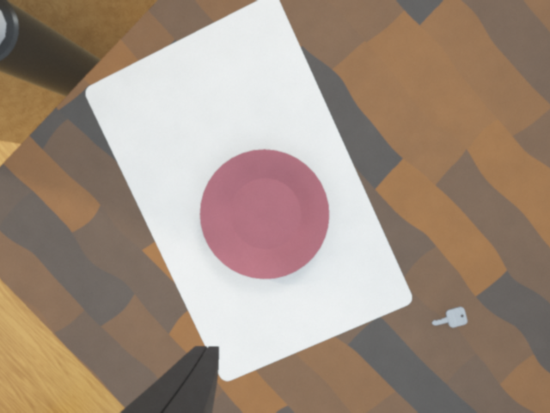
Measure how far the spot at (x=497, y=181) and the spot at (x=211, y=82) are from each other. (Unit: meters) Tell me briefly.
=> approx 0.386 metres
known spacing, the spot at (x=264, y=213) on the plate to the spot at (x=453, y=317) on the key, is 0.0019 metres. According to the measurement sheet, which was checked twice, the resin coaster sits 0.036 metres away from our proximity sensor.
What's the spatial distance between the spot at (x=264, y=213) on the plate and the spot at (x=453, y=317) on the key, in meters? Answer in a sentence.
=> I think there's been a mix-up: it looks like 0.28 metres, not 0.0019 metres.
